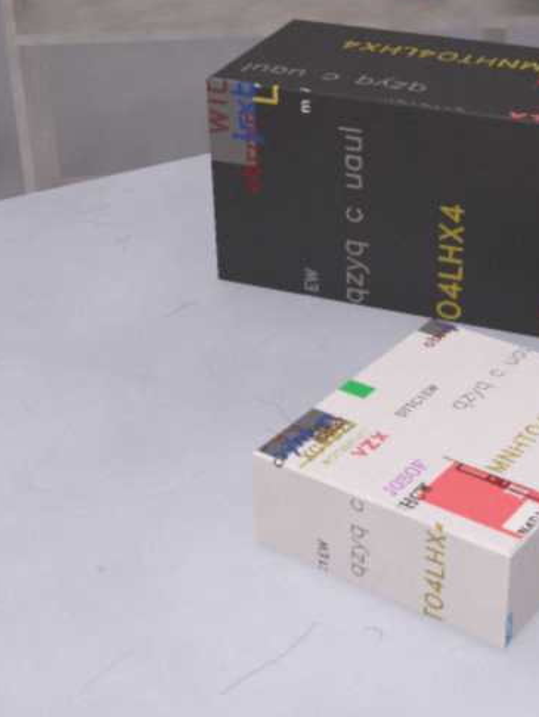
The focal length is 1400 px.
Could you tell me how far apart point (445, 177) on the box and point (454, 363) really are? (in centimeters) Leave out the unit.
7.7
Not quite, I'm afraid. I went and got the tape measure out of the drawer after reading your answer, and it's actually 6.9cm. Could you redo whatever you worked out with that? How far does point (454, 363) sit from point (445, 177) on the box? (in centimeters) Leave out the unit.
6.9
